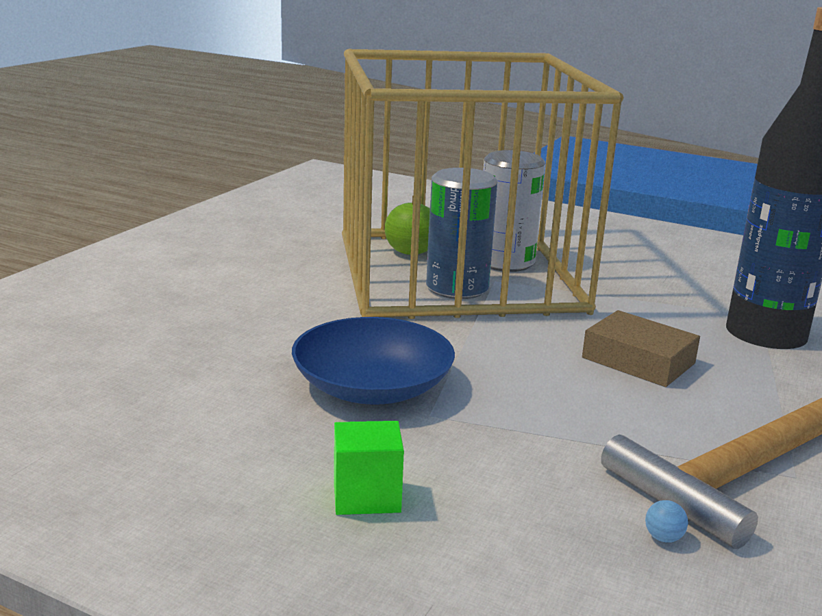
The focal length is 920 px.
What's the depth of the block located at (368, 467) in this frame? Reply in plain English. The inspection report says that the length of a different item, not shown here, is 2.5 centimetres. The block located at (368, 467) sits about 59.1 centimetres away.
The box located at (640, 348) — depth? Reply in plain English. Depth: 78.9 centimetres.
